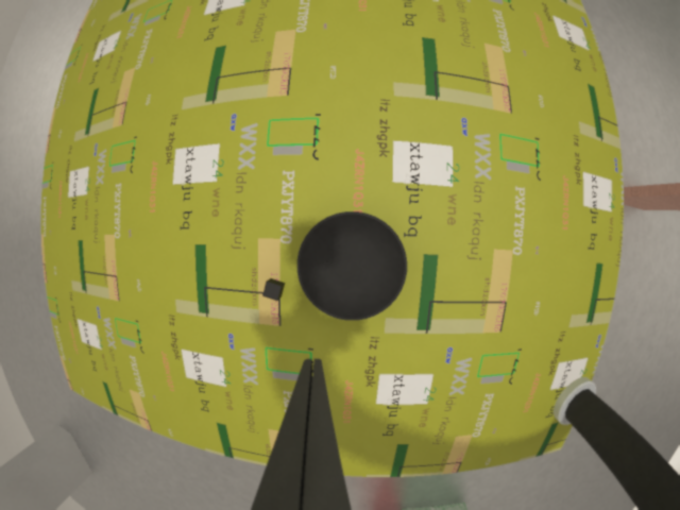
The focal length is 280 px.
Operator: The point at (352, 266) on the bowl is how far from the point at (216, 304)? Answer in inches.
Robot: Around 7.4 inches, point to point.
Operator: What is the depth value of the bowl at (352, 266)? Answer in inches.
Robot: Its depth is about 12.7 inches.
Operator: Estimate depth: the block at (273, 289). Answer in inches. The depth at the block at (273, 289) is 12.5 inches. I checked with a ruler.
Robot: The camera is 12.5 inches from the block at (273, 289).
